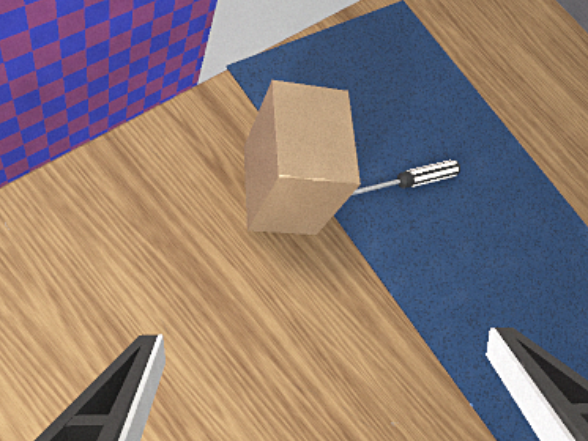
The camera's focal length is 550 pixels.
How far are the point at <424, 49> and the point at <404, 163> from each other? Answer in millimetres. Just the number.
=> 129
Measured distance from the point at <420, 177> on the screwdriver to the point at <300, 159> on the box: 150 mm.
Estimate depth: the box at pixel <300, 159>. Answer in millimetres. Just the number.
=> 330
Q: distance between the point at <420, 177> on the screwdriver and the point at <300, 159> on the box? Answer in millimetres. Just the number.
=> 150
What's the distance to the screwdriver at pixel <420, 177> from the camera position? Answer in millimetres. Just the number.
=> 444
